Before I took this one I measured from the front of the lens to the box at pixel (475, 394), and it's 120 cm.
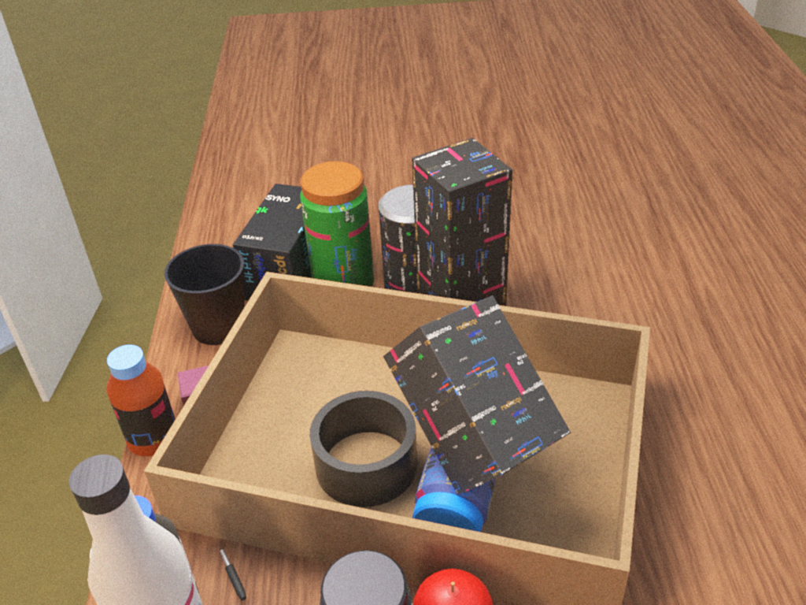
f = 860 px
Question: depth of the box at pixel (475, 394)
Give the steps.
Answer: Depth = 120.0 cm, as given
Answer: 120.0 cm
